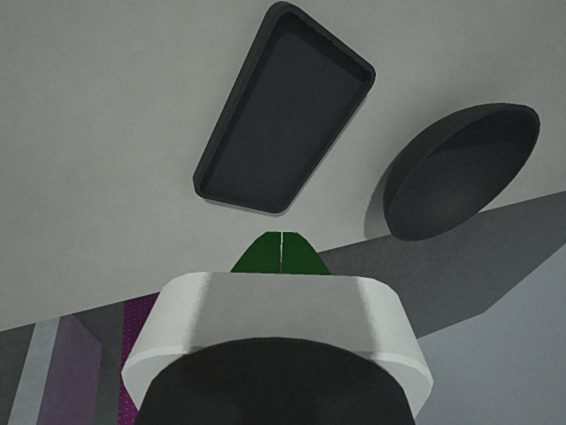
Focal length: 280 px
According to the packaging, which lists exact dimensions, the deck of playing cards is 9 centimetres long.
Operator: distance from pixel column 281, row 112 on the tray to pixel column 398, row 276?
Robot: roughly 267.5 centimetres
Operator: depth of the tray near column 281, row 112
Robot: roughly 18.6 centimetres
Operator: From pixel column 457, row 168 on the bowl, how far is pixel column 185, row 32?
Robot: roughly 27.7 centimetres
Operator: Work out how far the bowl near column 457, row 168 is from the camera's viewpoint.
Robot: roughly 28.9 centimetres
